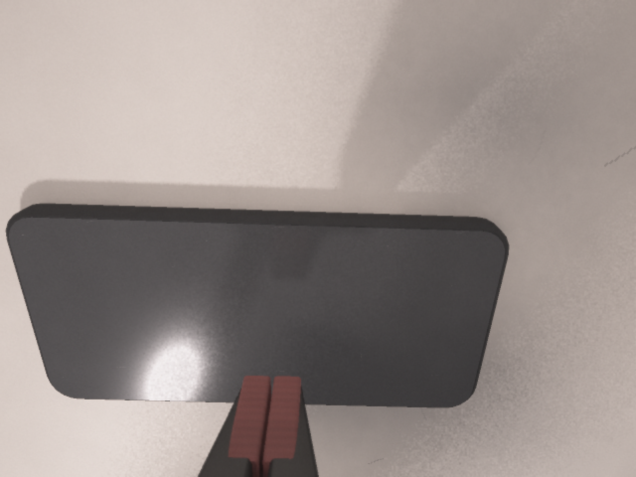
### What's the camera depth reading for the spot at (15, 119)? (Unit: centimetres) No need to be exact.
The camera is 12 centimeters from the spot at (15, 119).

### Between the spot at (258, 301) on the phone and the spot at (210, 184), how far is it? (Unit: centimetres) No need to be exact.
roughly 4 centimeters

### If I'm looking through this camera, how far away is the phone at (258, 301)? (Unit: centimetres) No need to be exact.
Estimated at 14 centimeters.

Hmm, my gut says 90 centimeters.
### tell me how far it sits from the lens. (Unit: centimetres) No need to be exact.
Estimated at 14 centimeters.

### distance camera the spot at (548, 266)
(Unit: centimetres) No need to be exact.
14 centimeters or so.

